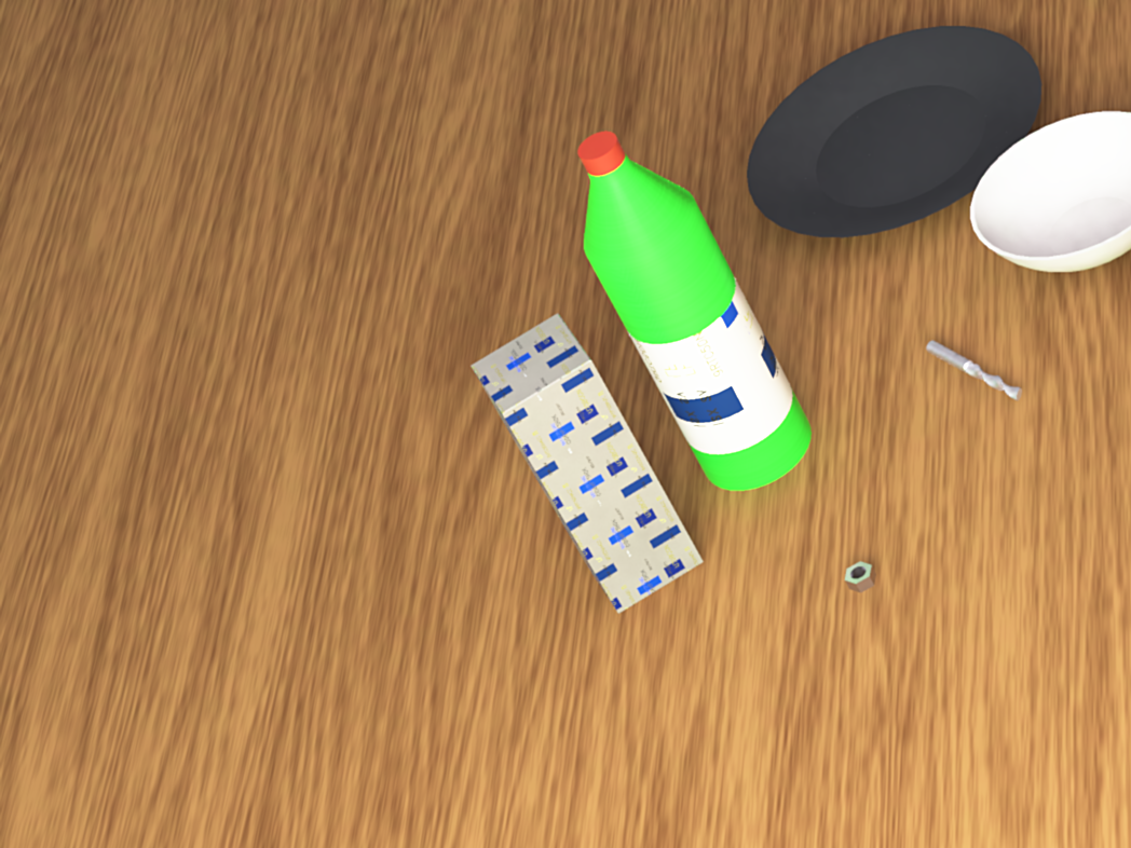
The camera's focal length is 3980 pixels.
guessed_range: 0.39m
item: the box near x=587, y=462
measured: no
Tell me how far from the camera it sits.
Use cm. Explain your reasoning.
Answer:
Physical span ≈ 7.5 cm
Opposite edges: (542, 489), (633, 437)
Apparent span = √((633 - 542)² + (489 - 437)²) = 105 px
Depth = focal length · physical span / apparent span = 3980 · 7.5 / 105 = 284.3 cm
